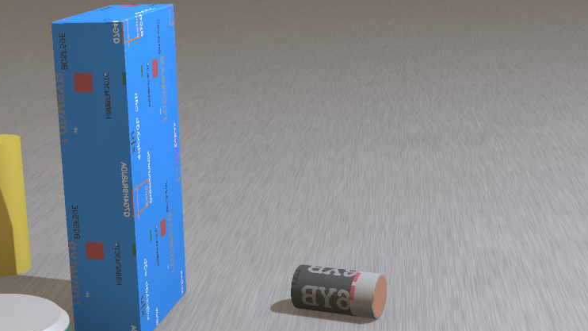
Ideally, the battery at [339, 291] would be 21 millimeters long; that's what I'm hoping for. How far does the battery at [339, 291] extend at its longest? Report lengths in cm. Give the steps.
Depth ≈ 65.9 cm
Edge pixels: (292, 285), (386, 297)
Size in pixels = √((386 − 292)² + (297 − 285)²) = 95 px
Focal length ≈ 1150 px
True size = depth × size in pixels / focal length = 65.9 × 95 / 1150 = 5.4 cm
